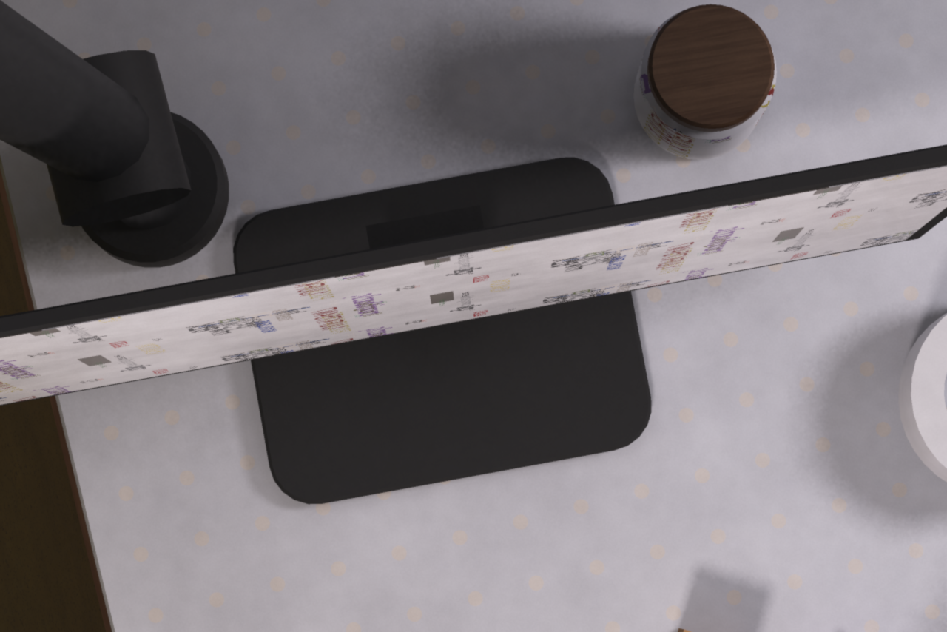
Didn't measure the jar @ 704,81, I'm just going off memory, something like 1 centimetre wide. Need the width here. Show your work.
Depth: about 153.0 cm
Edges: (643, 54), (765, 109)
Span in the image = sqrt((765 - 643)^2 + (109 - 54)^2) = 134 px
Focal length: about 2820 px
Physical span = depth * span in the image / focal length = 153.0 * 134 / 2820 = 7.3 cm
